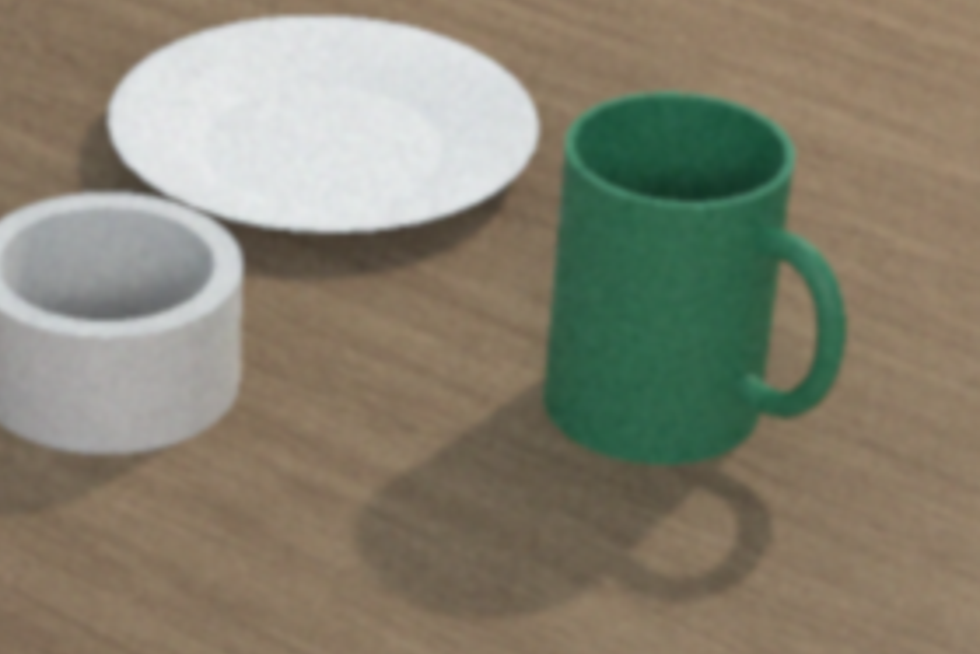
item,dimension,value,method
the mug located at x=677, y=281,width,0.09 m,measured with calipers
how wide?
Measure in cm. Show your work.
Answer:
True size ≈ 9.0 cm (given)
So the width is 9.0 cm.
